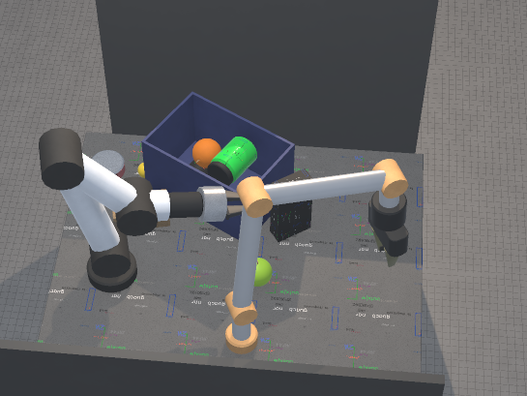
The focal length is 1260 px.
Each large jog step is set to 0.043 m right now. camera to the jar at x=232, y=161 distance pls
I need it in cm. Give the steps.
Real size ≈ 12.3 cm
Endpoints: (215, 178), (251, 142)
Size in pixels = √((251 − 215)² + (178 − 142)²) = 51 px
Depth = focal length × real size ÷ size in pixels = 1260 × 12.3 ÷ 51 = 303.9 cm
